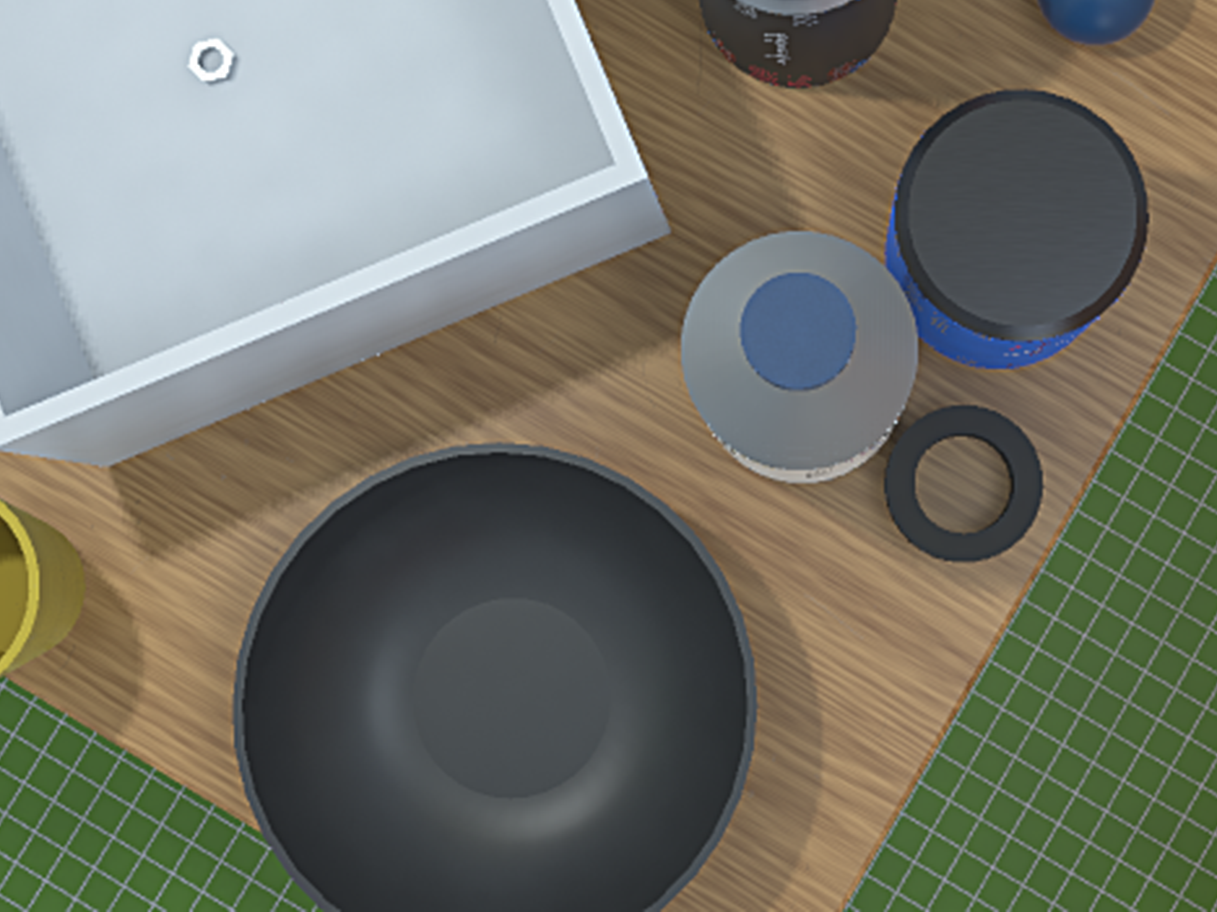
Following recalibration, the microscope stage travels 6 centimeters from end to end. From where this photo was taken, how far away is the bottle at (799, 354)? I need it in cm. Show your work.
True size ≈ 6.7 cm
Edge pixels: (715, 267), (886, 438)
Size in pixels = √((886 - 715)² + (438 - 267)²) = 242 px
Focal length ≈ 2570 px
Depth = focal length · true size / size in pixels = 2570 · 6.7 / 242 = 71.2 cm
